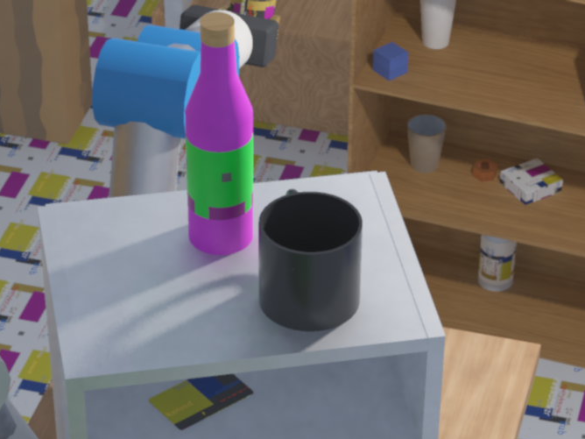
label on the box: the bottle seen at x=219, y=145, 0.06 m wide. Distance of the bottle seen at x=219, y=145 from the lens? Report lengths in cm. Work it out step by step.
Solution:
Physical span = 6.0 cm (from the question)
Endpoints: (186, 133), (252, 133)
Span in pixels = 252 − 186 = 66 px
Focal length ≈ 2200 px
Depth = focal length × physical span / span in pixels = 2200 × 6.0 / 66 = 200.0 cm
